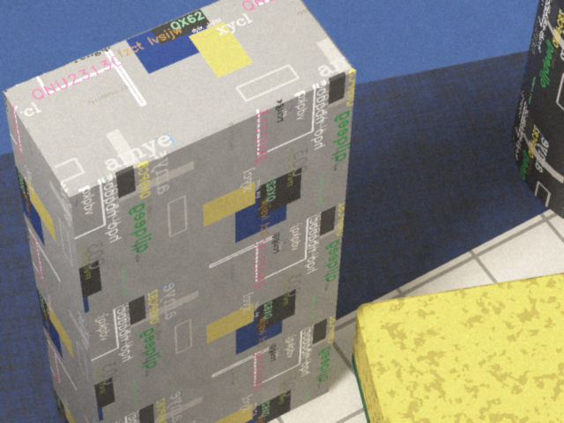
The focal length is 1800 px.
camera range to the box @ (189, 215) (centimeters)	50
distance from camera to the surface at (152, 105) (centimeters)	48
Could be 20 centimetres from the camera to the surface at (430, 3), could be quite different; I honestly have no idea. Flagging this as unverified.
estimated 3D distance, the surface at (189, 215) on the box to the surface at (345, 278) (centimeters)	17
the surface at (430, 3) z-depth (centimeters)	175
